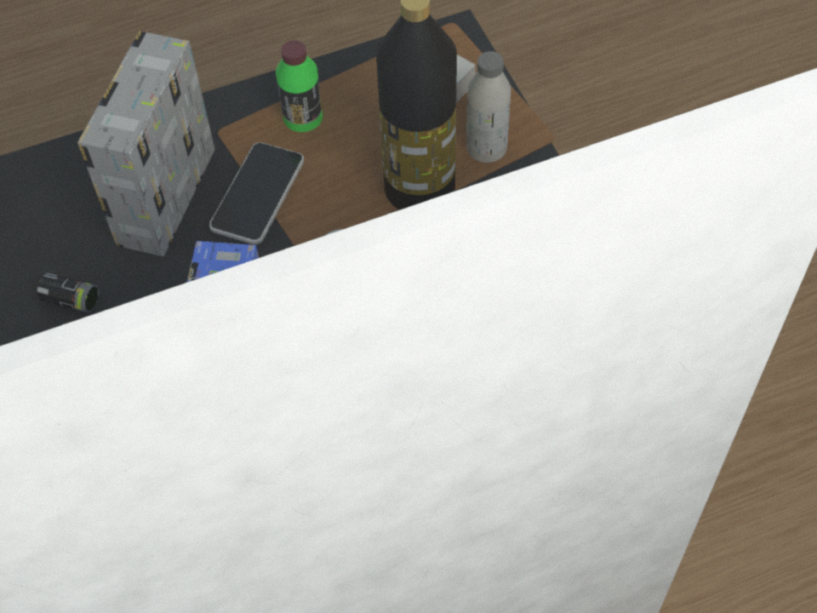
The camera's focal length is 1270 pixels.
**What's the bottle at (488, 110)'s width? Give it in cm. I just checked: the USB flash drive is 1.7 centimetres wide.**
approx. 5 centimetres

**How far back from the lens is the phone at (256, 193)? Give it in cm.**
approx. 156 centimetres

